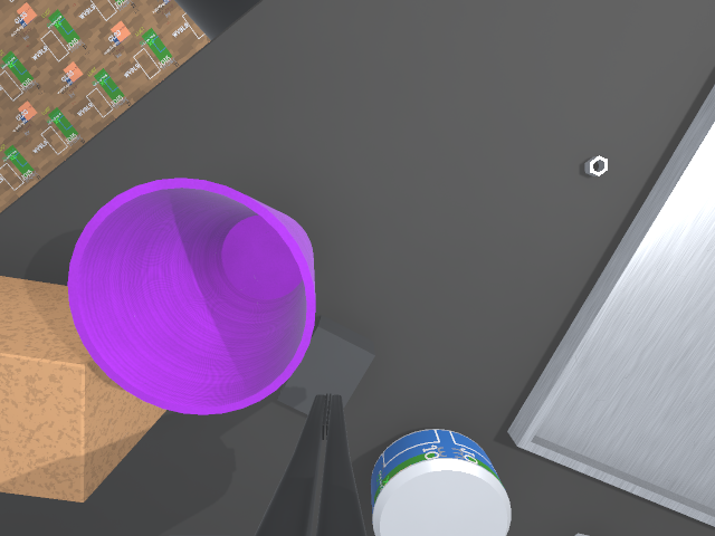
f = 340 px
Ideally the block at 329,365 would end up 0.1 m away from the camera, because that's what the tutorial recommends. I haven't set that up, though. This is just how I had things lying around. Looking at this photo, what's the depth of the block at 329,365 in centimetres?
Roughly 20.2 cm.
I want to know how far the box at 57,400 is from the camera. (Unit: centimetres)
Roughly 13.7 cm.
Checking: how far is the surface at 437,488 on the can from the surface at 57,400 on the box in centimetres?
Roughly 19.4 cm.
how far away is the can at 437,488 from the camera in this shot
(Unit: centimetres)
Roughly 20.1 cm.
